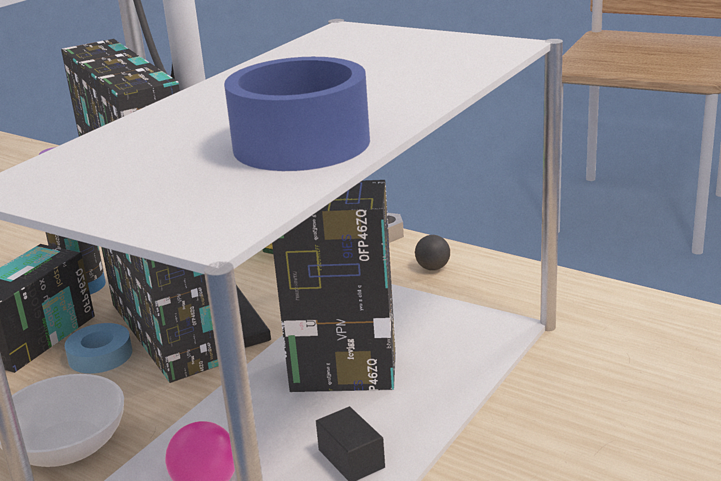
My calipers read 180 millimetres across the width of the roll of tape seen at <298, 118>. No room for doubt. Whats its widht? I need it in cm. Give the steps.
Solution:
Real size = 18.0 cm (as stated)
Answer: 18.0 cm
